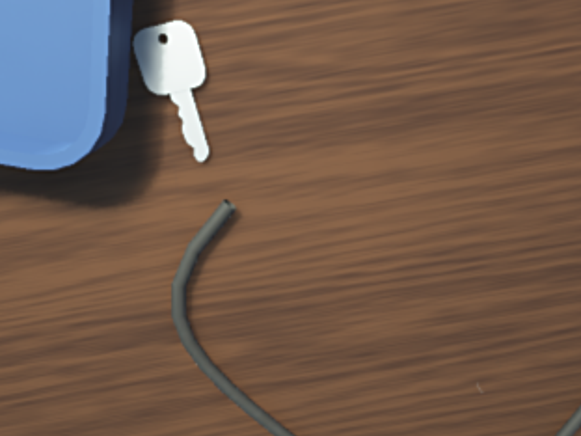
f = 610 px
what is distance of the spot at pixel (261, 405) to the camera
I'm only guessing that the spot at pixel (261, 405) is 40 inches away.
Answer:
11.6 inches.
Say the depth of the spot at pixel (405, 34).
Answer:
9.6 inches.
